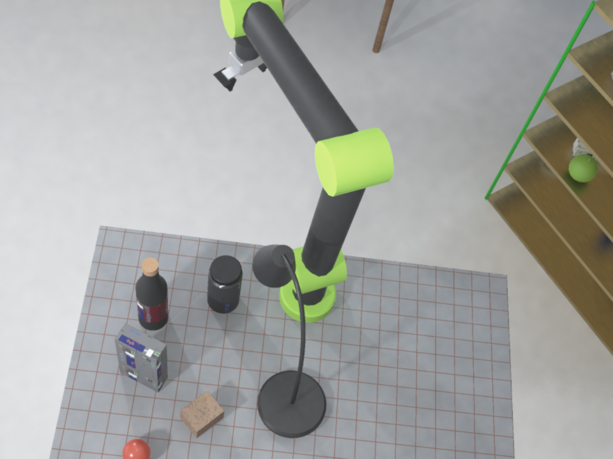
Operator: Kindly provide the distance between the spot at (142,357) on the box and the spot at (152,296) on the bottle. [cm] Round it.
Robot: roughly 12 cm
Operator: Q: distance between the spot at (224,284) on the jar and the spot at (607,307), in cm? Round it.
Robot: roughly 166 cm
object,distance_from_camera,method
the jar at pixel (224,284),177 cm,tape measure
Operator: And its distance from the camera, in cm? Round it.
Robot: 177 cm
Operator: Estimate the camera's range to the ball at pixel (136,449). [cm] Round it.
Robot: roughly 168 cm
